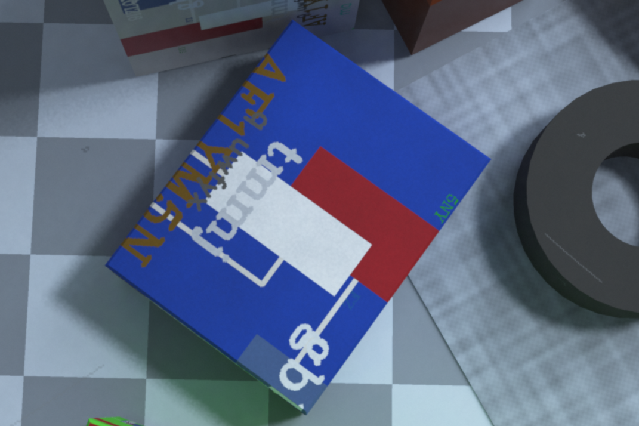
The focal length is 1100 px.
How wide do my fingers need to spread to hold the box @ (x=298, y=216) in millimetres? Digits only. 71
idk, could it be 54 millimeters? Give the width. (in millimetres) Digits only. 71
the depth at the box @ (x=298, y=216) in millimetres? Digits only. 318
